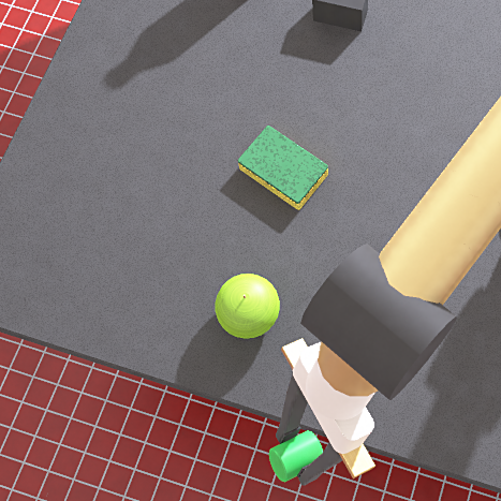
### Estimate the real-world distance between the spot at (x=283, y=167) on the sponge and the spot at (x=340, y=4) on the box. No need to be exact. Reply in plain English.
Estimated: 26 centimeters.

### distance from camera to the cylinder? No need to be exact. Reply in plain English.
93 centimeters from the camera.

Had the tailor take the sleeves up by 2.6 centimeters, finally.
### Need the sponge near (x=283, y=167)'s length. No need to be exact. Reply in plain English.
11 centimeters.

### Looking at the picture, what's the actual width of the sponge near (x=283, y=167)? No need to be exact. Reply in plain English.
Just about 7 centimeters.

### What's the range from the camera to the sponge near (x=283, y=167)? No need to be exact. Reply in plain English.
Around 138 centimeters.

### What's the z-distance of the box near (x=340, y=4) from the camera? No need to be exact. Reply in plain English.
146 centimeters.

